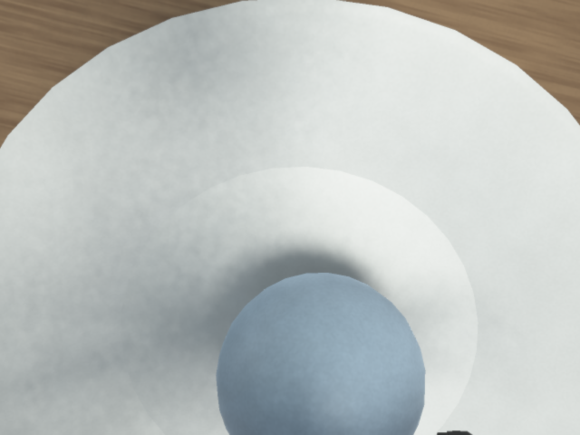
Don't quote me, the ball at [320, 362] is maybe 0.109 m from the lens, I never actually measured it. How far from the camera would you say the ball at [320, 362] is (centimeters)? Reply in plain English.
Approximately 10.2 cm.
